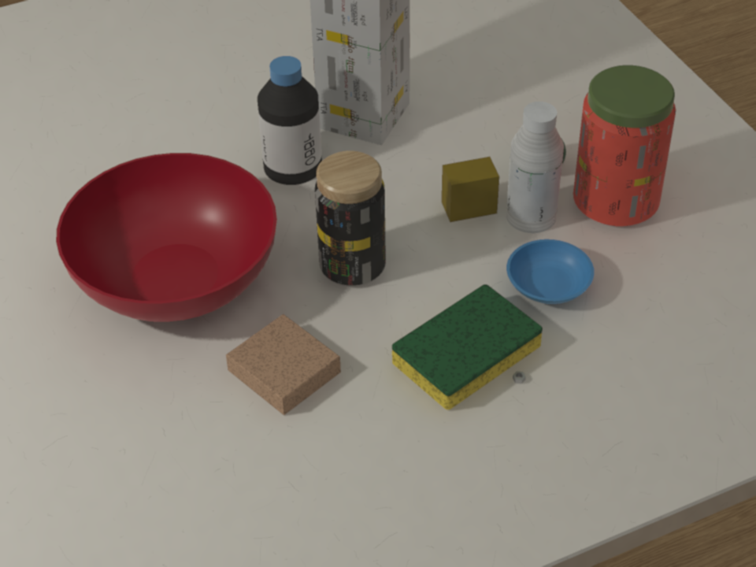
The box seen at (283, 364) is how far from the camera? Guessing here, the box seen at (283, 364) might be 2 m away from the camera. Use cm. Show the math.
Real size ~ 7.6 cm
Edge pixels: (251, 337), (317, 390)
Size in pixels = sqrt((317 - 251)**2 + (390 - 337)**2) = 85 px
Focal length ~ 1410 px
Depth = focal length * real size / size in pixels = 1410 * 7.6 / 85 = 126.1 cm
